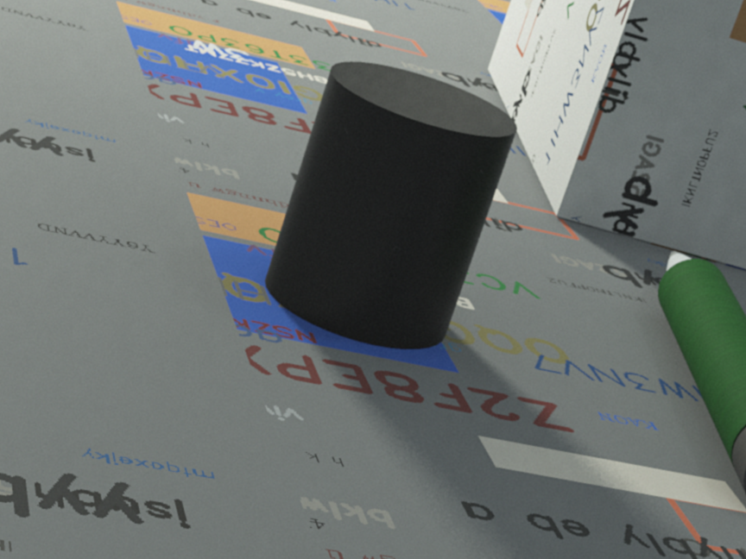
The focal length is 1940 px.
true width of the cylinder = 3.8 cm.
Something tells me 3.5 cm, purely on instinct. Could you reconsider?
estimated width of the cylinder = 3.8 cm.
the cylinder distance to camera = 37 cm.
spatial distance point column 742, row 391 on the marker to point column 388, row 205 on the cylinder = 7.8 cm.
